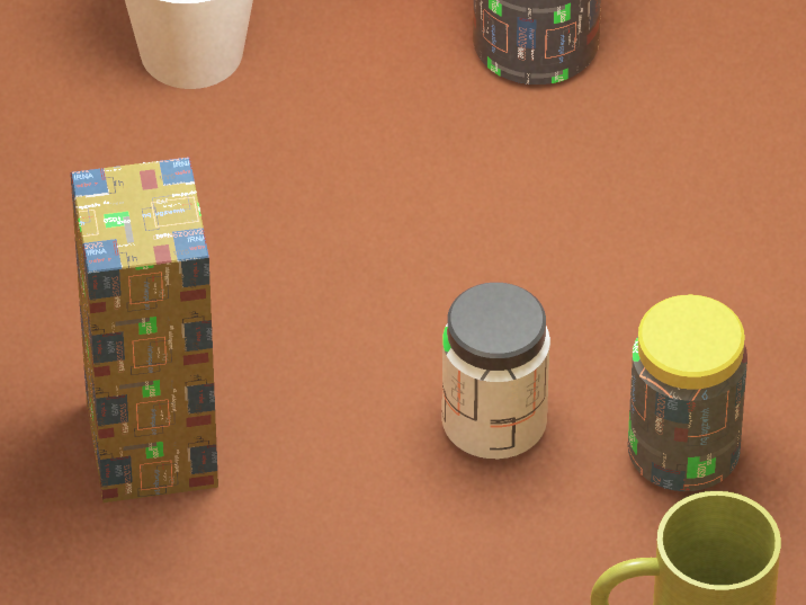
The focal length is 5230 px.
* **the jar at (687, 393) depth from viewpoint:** 2.93 metres
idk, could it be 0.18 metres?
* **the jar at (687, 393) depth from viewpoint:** 2.93 metres
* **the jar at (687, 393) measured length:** 0.12 metres
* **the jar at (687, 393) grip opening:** 0.06 metres
